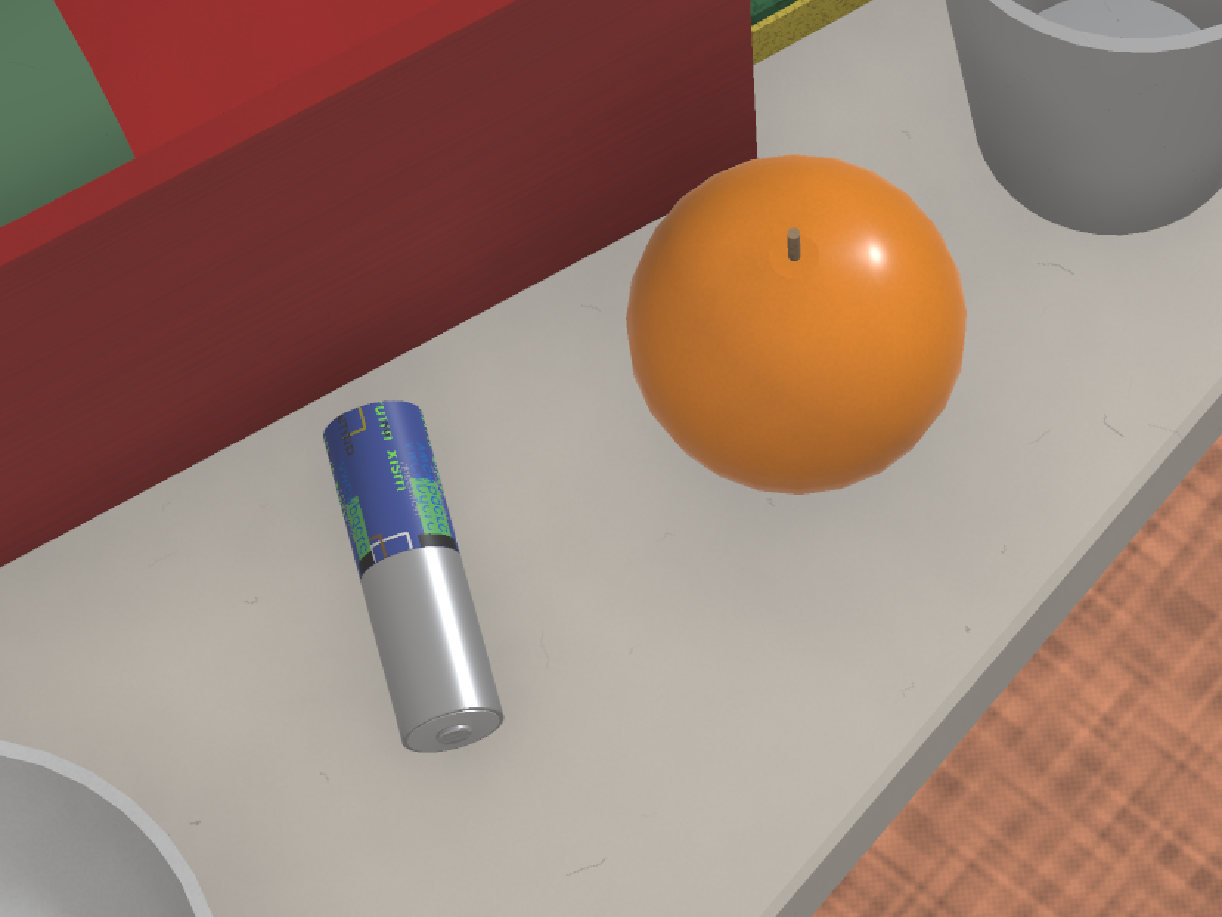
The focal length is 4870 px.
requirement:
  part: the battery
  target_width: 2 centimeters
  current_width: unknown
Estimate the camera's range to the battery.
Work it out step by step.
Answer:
Actual span ≈ 2.0 cm
Edges: (363, 588), (462, 563)
Span in the image = sqrt((462 - 363)^2 + (588 - 563)^2) = 102 px
Depth = focal length * actual span / span in the image = 4870 * 2.0 / 102 = 95.5 cm
